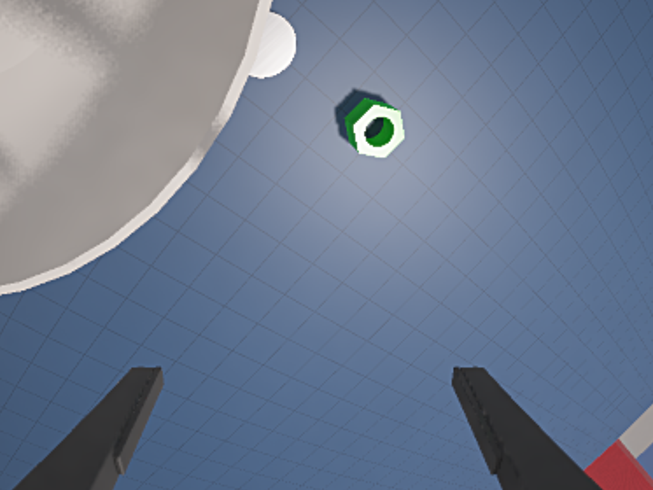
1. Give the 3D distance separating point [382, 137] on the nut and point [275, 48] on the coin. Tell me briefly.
5.5 cm or so.
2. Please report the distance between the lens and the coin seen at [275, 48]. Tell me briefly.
I'd estimate 16.7 cm.
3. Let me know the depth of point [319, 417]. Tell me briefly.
Approximately 27.9 cm.
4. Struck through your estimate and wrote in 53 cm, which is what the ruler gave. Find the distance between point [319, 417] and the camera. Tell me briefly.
You said it's 53 cm.
